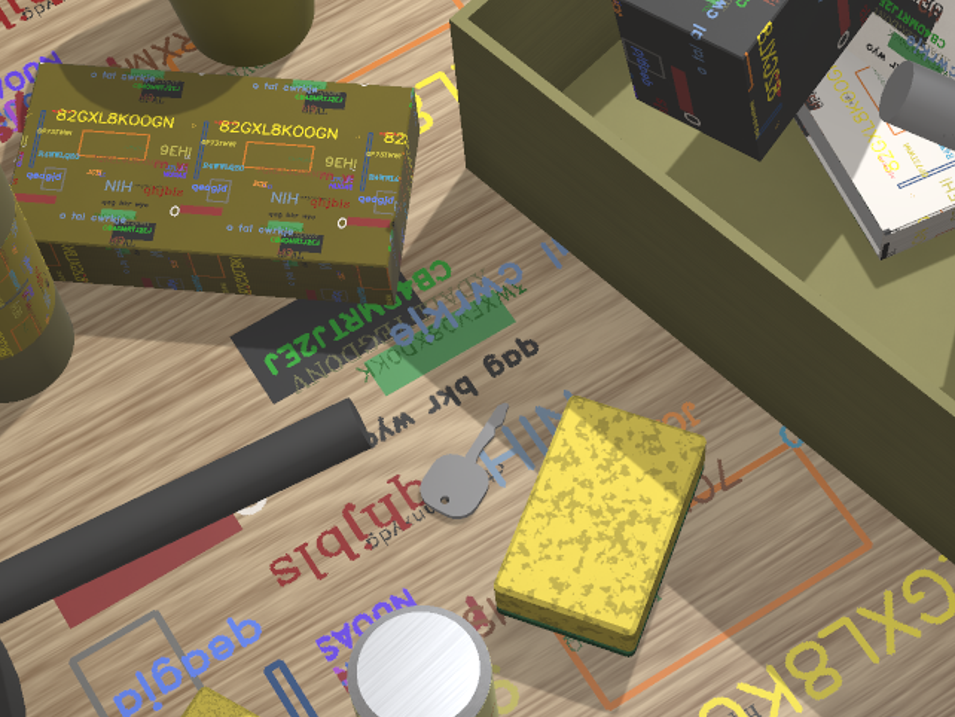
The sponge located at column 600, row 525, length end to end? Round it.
~0.1m
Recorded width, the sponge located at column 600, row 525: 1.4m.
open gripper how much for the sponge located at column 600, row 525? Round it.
Roughly 0.07m. The 1.4m figure must have the wrong number or unit.
